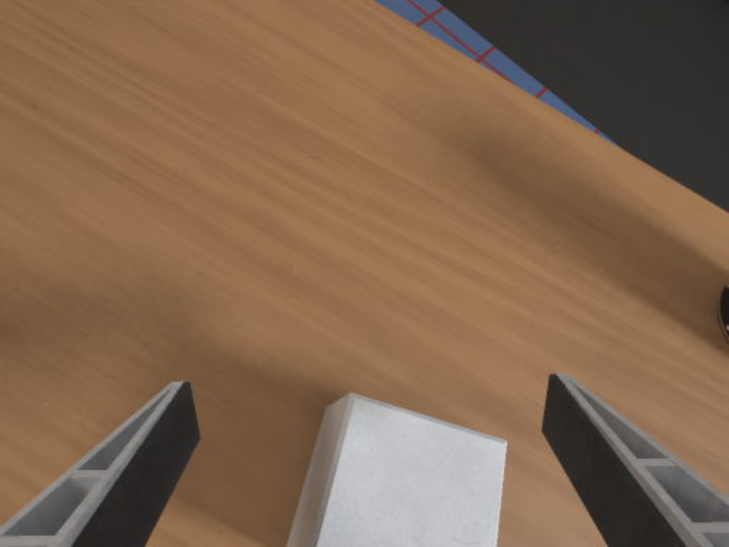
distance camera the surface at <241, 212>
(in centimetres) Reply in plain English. The surface at <241, 212> is at a depth of 18.1 cm.
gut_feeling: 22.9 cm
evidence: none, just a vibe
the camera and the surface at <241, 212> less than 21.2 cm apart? Yes
